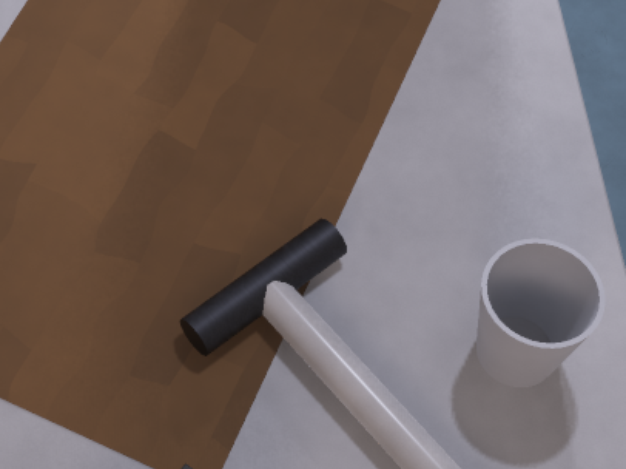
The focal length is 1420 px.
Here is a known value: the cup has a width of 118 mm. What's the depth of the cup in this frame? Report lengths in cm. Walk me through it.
Actual span ≈ 11.8 cm, as given
Edges: (478, 358), (580, 255)
Apparent span = √((580 − 478)² + (358 − 255)²) = 145 px
Depth = focal length × actual span ÷ apparent span = 1420 × 11.8 ÷ 145 = 115.6 cm
